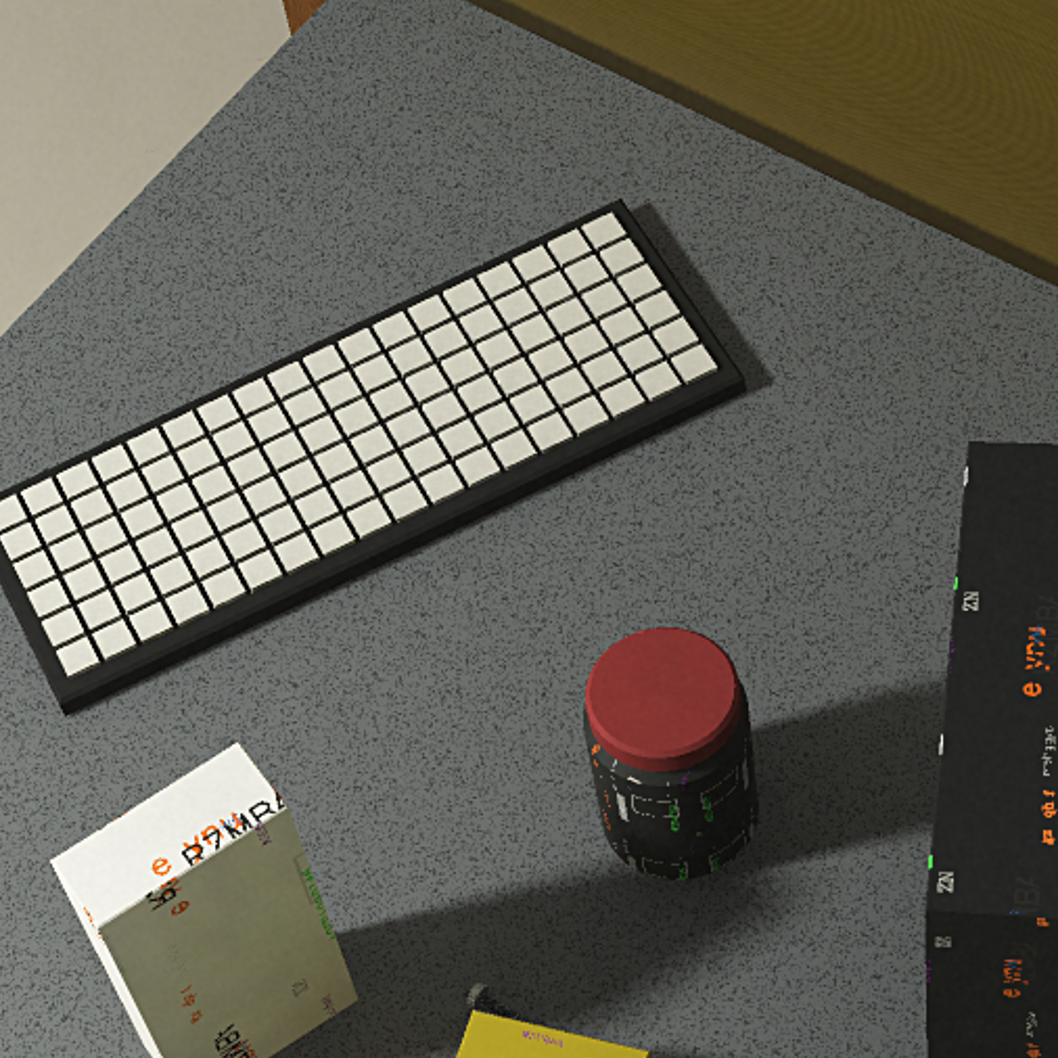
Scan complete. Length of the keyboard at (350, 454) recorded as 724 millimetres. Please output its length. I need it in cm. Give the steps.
Actual size ≈ 72.4 cm (from the question)
So the length is 72.4 cm.
